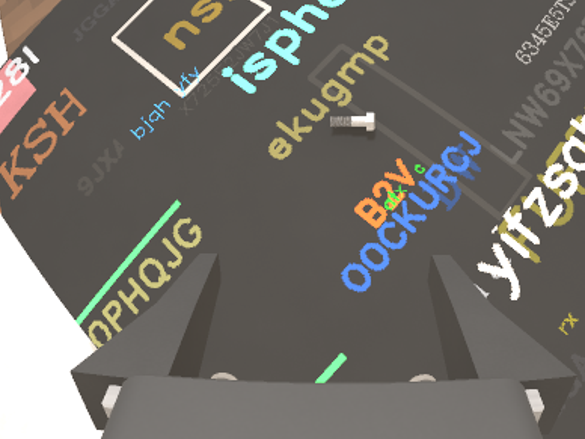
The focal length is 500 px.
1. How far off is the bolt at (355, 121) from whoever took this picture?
Approximately 21.8cm
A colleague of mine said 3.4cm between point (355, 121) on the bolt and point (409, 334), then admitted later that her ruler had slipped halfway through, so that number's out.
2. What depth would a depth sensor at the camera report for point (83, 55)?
Approximately 27.4cm
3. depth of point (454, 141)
Approximately 21.2cm
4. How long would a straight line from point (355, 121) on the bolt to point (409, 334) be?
Approximately 9.6cm
